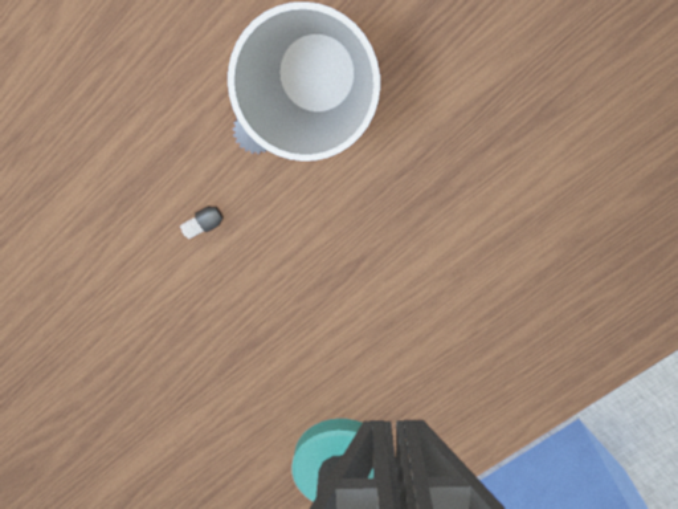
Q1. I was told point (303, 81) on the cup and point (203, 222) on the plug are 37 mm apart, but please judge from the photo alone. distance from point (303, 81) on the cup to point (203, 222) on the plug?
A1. Roughly 130 mm

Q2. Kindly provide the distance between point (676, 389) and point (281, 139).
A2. Roughly 1504 mm

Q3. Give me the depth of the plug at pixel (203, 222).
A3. Roughly 437 mm

